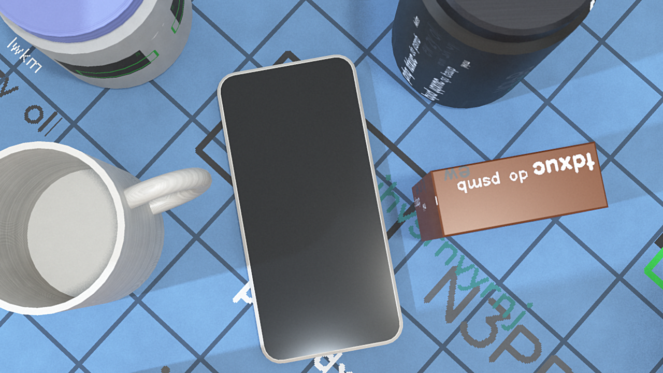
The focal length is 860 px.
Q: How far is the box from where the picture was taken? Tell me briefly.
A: About 0.38 meters from the camera.
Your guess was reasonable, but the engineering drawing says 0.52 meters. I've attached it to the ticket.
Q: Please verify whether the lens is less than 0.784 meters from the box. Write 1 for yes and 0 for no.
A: 1
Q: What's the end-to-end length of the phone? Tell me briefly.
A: 0.216 meters end to end.
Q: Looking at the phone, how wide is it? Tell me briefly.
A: 0.104 meters wide.
